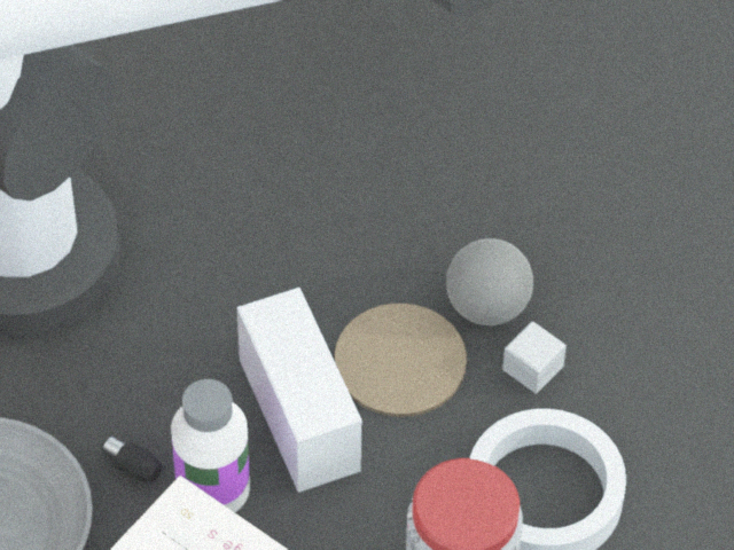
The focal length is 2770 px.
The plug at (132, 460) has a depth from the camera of 5.7ft.
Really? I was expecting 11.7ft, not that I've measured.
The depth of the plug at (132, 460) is 5.7ft.
